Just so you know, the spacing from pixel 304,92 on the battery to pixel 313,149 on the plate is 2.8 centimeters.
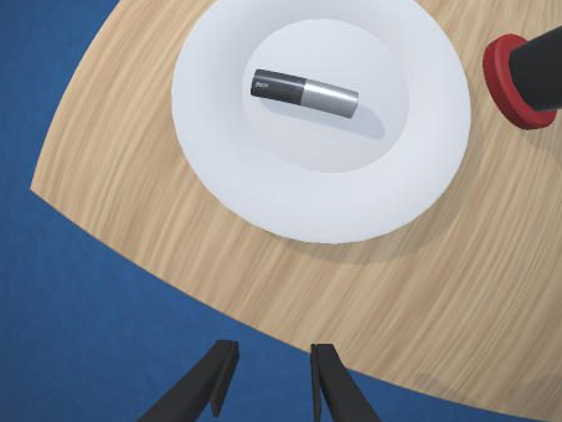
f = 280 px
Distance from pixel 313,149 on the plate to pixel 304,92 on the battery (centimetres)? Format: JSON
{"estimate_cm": 2.8}
